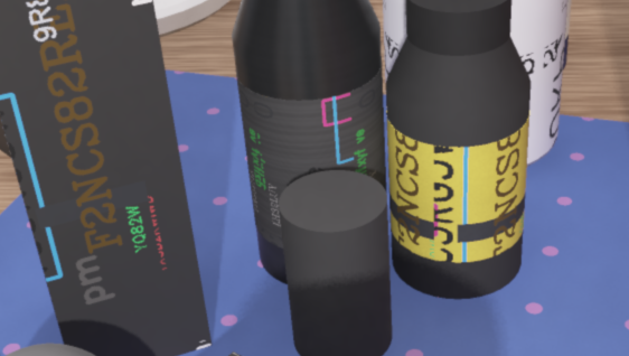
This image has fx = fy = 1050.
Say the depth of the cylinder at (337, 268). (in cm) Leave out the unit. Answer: 28.6
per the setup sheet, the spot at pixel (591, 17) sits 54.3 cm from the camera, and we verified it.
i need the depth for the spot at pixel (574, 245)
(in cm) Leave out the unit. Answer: 38.2
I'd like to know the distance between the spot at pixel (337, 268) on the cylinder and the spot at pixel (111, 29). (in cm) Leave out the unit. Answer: 9.6
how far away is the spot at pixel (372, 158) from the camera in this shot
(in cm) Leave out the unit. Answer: 35.2
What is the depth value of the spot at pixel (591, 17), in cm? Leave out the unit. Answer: 54.3
